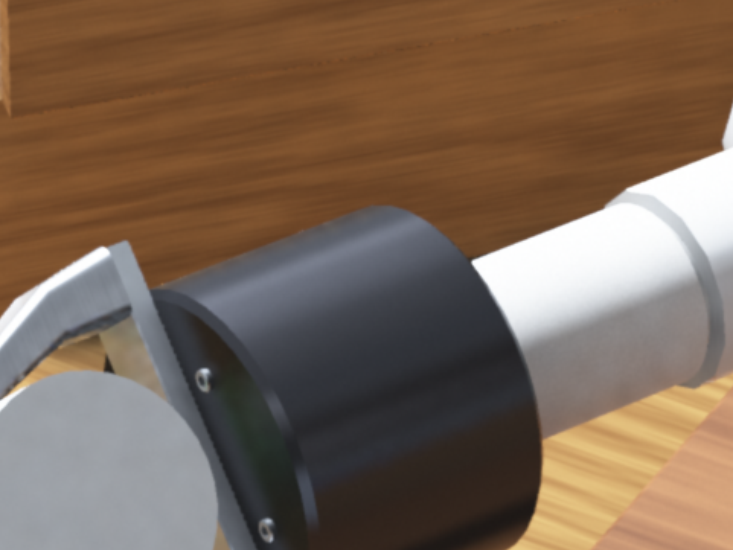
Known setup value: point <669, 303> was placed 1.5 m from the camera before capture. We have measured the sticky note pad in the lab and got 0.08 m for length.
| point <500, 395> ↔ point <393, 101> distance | 1.38 m |
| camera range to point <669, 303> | 1.5 m |
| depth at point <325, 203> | 2.84 m |
